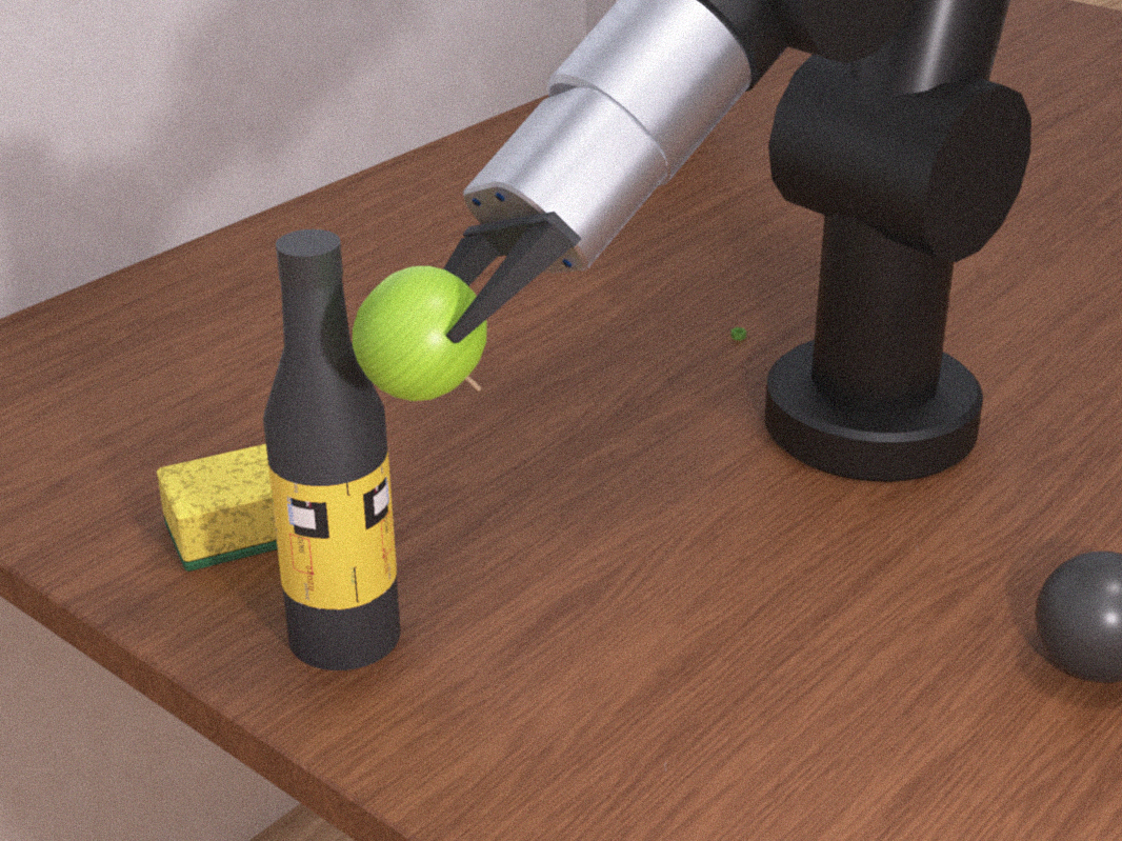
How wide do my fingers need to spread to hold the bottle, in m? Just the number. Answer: 0.058
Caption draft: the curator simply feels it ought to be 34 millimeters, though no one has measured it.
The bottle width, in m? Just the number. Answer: 0.058
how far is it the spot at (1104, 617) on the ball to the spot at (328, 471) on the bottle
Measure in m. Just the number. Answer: 0.385
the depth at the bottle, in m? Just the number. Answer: 0.802
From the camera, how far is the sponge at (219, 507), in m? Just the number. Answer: 0.929
